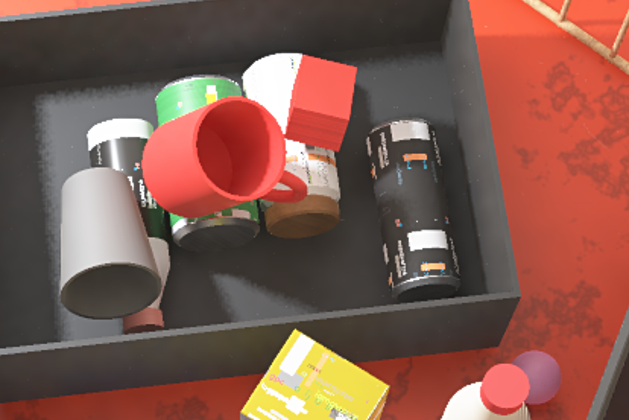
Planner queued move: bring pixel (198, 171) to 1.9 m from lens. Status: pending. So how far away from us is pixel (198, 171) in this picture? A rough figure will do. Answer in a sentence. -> In camera coordinates, pixel (198, 171) has a depth of 1.6 m.
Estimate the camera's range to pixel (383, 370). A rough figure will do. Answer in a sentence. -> The camera sees pixel (383, 370) at a depth of 1.7 m.
